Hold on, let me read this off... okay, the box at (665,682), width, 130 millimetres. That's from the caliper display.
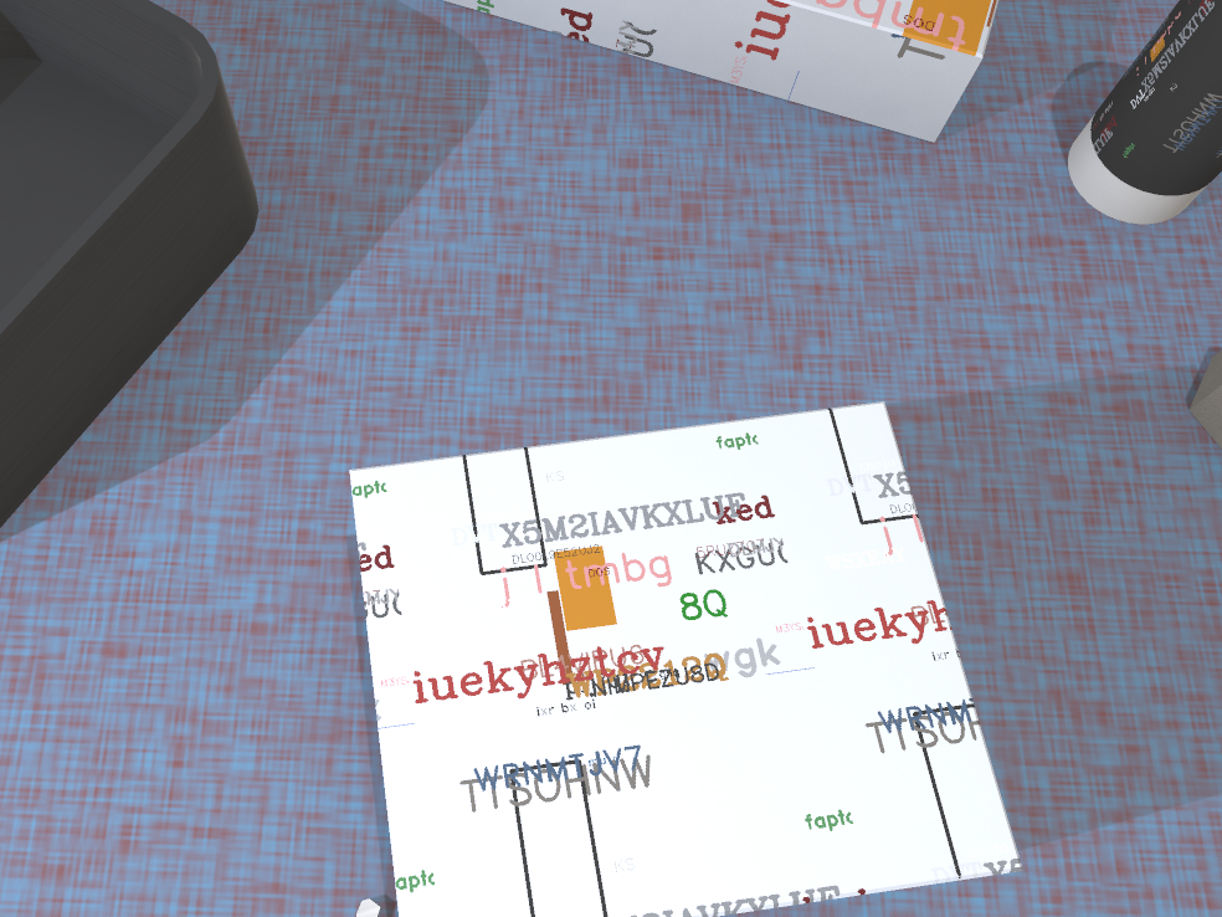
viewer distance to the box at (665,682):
239 millimetres
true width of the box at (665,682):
130 millimetres
